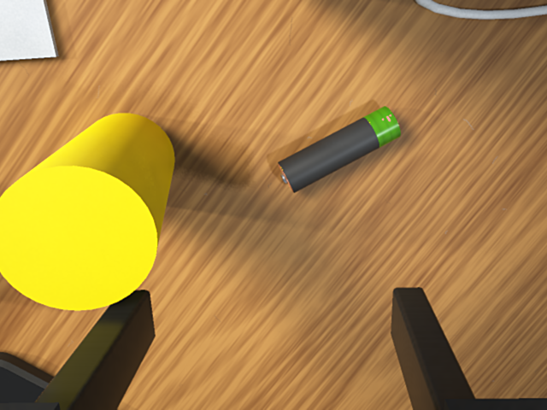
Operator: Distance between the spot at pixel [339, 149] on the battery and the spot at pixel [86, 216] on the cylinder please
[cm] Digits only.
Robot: 10.6
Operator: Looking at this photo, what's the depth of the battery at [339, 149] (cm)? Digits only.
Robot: 18.8
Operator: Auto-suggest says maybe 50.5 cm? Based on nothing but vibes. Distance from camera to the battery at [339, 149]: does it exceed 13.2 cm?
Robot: yes
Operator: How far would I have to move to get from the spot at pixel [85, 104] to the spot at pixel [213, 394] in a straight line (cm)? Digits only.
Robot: 14.3
